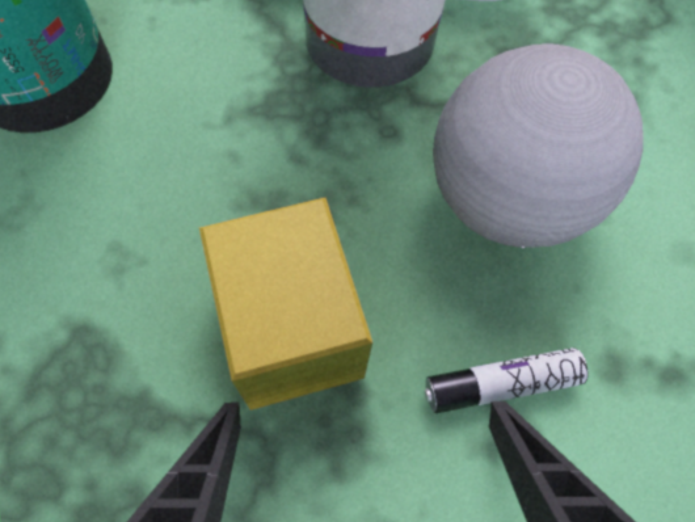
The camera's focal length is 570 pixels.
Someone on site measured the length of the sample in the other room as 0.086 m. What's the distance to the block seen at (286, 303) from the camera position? 0.136 m
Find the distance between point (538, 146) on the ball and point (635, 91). 0.103 m
